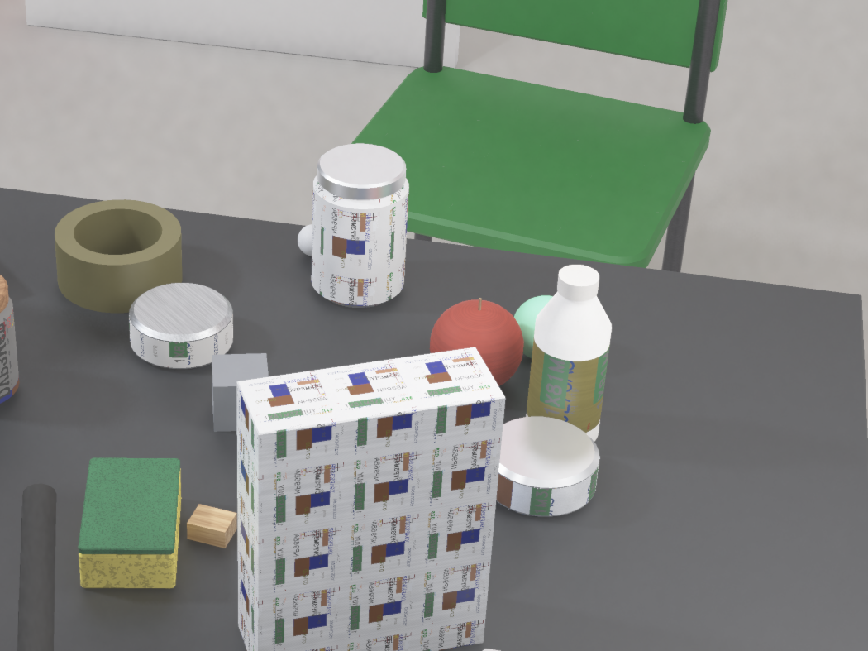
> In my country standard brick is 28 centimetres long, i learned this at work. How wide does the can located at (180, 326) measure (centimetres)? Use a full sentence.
The span of the can located at (180, 326) from edge to edge is 8 centimetres.
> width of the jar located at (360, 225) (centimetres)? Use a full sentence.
For the jar located at (360, 225), the width is 8 centimetres.
